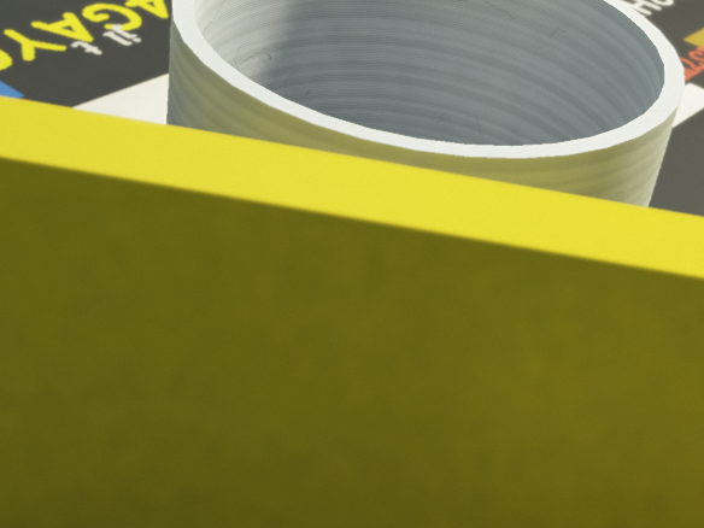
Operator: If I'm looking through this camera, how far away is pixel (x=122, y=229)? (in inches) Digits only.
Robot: 4.5
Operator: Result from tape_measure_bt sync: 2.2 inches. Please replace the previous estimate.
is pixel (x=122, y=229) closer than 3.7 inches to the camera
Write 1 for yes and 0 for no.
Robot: 1
